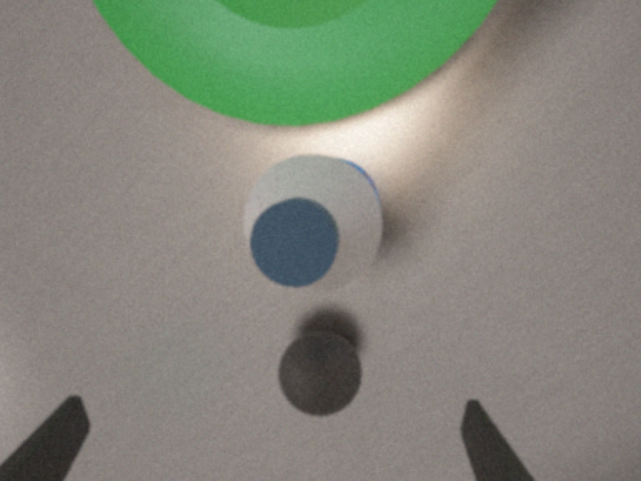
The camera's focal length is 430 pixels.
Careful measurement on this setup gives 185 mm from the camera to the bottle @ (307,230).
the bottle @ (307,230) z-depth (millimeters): 185
